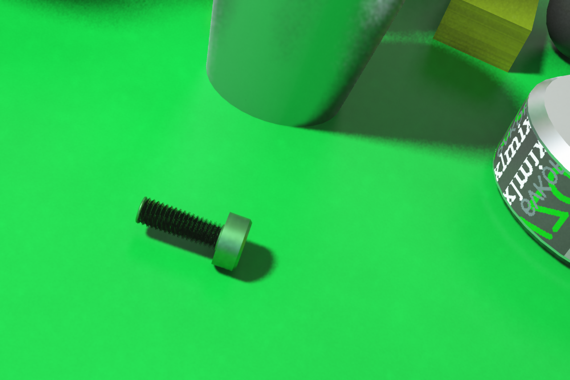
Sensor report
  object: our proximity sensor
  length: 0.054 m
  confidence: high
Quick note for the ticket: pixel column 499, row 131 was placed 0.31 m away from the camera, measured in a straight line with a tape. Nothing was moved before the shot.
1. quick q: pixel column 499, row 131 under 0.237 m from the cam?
no
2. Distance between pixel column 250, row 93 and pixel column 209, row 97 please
It comes to 0.016 m.
